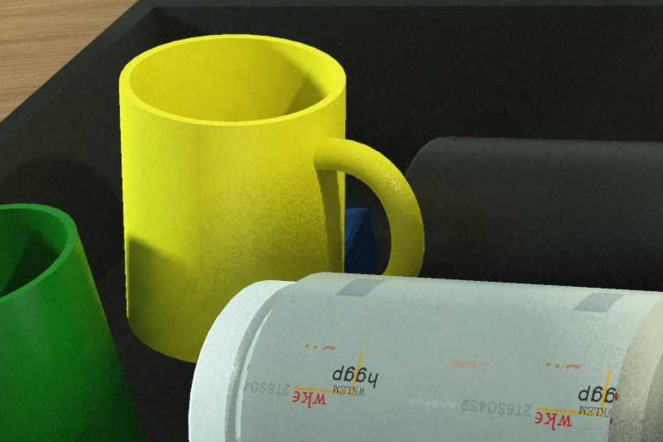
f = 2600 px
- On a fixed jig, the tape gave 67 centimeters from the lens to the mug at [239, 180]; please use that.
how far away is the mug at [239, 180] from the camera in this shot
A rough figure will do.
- 67 centimeters.
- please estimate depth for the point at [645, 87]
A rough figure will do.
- Depth: 76 centimeters.
